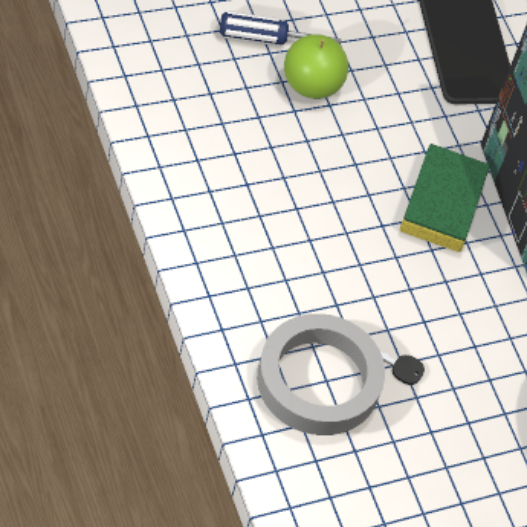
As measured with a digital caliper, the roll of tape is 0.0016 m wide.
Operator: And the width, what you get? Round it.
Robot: That 0.0016 m doesn't fit this picture. I'd estimate 0.1 m.
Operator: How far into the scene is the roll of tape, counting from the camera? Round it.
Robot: about 1.6 m
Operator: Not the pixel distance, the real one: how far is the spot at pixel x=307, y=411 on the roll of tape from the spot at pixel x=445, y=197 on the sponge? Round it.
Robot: about 0.3 m
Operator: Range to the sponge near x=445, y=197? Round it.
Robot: about 1.7 m
